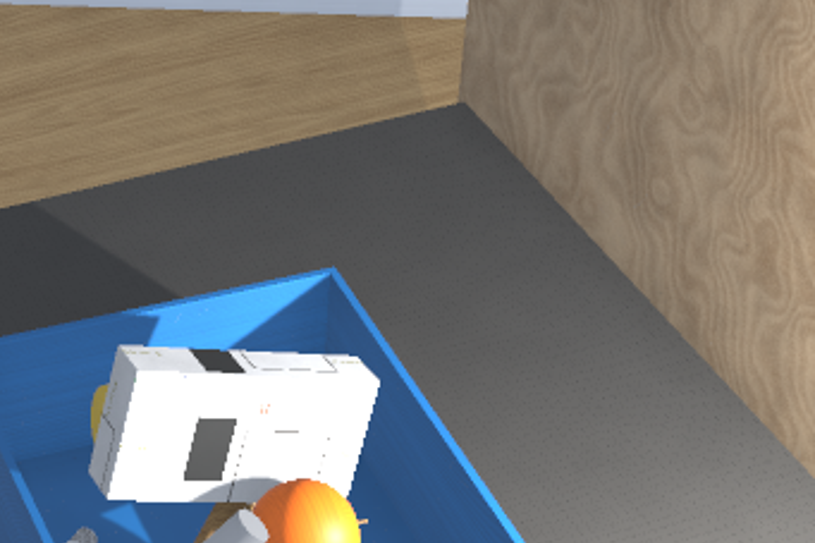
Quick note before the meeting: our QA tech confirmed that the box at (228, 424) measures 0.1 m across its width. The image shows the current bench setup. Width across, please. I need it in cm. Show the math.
Real size ≈ 10.0 cm, as given
Answer: 10.0 cm
